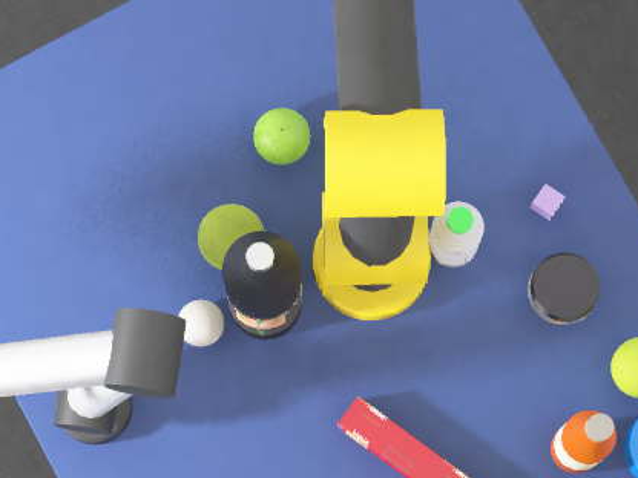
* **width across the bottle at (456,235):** 6 cm
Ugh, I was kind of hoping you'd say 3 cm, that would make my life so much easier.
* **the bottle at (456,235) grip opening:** 6 cm
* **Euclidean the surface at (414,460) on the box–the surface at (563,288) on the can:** 28 cm
